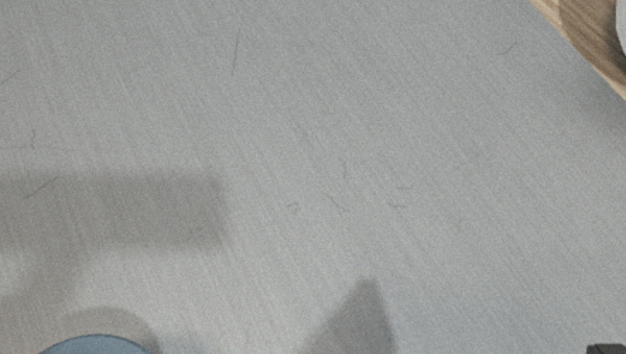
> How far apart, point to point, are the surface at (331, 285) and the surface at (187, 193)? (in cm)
5.9cm
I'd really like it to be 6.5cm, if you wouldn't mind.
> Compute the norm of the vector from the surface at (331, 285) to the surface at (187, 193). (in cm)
5.9cm
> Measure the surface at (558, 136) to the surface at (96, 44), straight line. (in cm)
18.6cm
